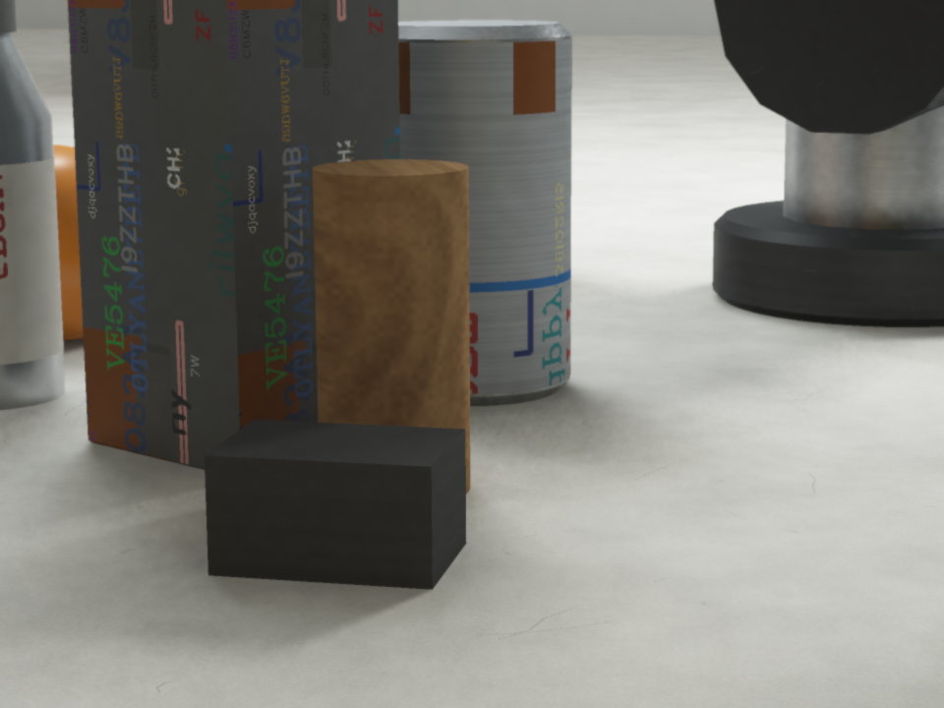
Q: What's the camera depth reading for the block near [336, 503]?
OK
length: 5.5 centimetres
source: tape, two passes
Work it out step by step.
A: Real size ≈ 5.5 cm (your figure)
Endpoints: (206, 498), (465, 510)
Size in pixels = √((465 - 206)² + (510 - 498)²) = 259 px
Focal length ≈ 1940 px
Distance from the camera = focal length · real size / size in pixels = 1940 · 5.5 / 259 = 41.2 cm
